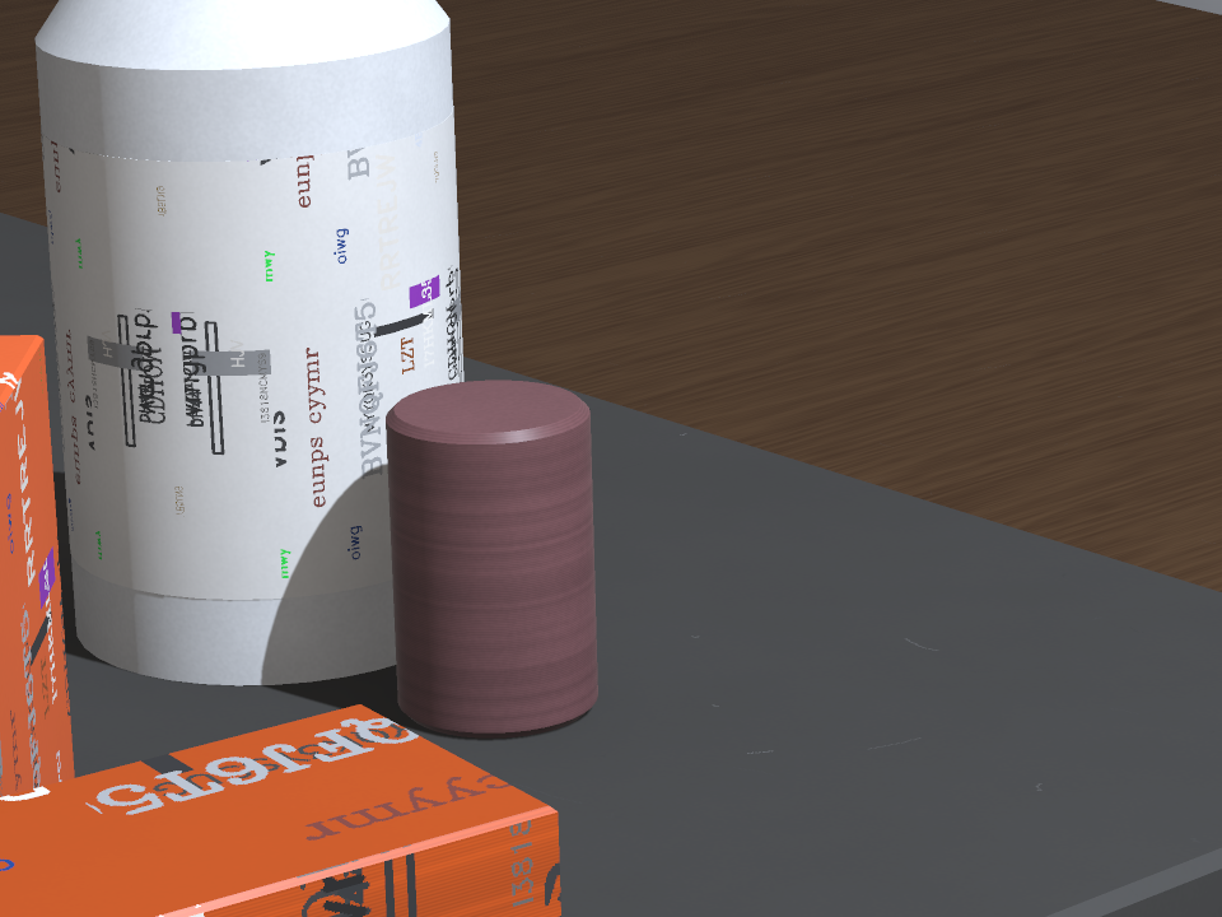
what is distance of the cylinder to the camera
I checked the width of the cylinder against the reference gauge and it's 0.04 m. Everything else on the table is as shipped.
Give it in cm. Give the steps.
Real size ≈ 4.0 cm, as given
Edge pixels: (392, 563), (593, 555)
Size in pixels = sqrt((593 - 392)^2 + (563 - 555)^2) = 201 px
Focal length ≈ 3870 px
Distance = focal length * real size / size in pixels = 3870 * 4.0 / 201 = 77.0 cm
